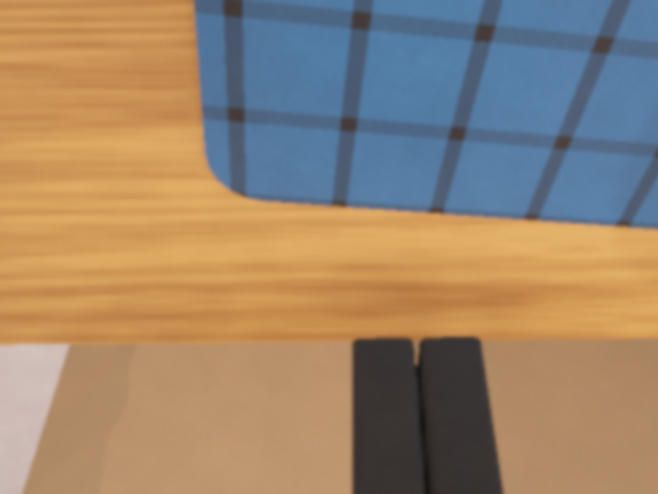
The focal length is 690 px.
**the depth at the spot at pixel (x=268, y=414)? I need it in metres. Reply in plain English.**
Somewhere near 0.553m.

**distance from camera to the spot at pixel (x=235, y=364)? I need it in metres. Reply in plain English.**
Approximately 0.587m.

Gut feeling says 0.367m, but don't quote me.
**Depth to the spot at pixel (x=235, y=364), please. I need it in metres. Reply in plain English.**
Roughly 0.587m.

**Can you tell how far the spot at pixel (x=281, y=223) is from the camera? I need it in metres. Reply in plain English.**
Roughly 0.164m from the viewpoint.

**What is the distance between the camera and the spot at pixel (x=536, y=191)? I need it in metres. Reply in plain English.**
0.154m or so.

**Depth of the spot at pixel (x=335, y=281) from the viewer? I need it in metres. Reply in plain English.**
I'd estimate 0.179m.

